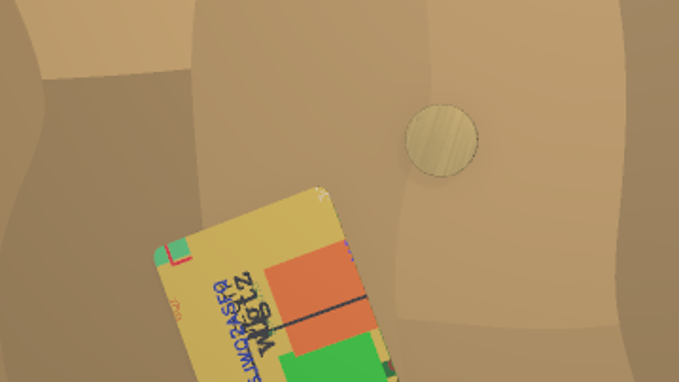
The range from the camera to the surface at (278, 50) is 22.9 centimetres.
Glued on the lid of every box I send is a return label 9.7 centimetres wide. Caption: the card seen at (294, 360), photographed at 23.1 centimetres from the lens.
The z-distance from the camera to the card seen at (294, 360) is 23.1 centimetres.
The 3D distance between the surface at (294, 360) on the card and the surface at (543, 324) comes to 6.9 centimetres.
